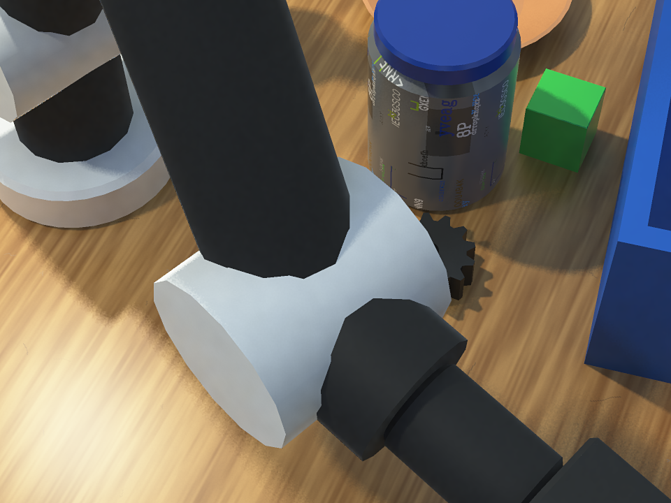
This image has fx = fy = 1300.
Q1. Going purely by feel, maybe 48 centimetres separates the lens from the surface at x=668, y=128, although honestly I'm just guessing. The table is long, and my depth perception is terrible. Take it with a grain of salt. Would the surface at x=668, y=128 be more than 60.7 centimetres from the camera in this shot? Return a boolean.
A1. true

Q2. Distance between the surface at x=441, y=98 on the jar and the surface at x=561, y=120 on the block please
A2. 10.8 centimetres

